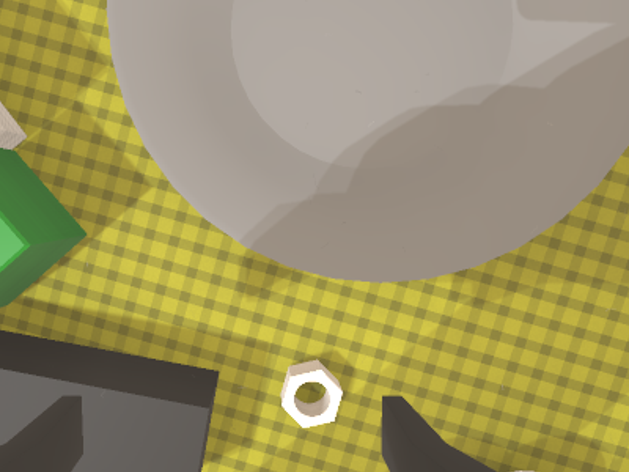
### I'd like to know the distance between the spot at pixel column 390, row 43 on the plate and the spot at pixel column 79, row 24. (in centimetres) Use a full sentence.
Between the spot at pixel column 390, row 43 on the plate and the spot at pixel column 79, row 24, the distance is 11.2 centimetres.

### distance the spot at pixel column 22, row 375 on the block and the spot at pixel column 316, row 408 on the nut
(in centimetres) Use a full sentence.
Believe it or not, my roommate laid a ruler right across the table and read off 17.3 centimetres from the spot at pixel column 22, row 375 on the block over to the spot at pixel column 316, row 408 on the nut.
Taking depth into account, the spot at pixel column 22, row 375 on the block and the spot at pixel column 316, row 408 on the nut are 17.3 centimetres apart.

